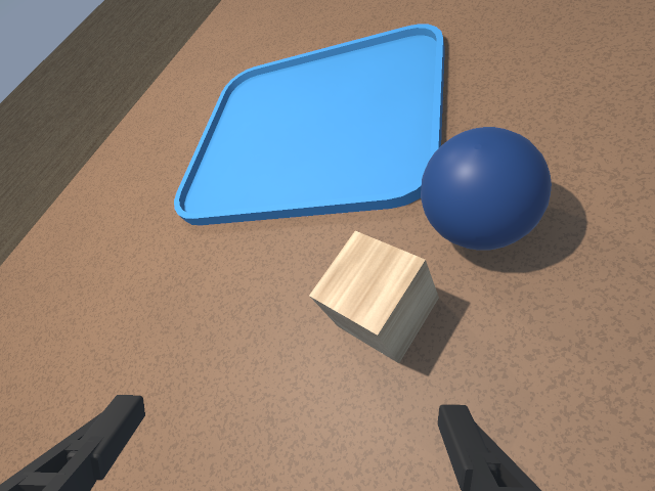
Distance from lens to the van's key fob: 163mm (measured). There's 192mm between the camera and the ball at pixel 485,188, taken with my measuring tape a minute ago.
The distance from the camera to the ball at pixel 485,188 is 192mm.
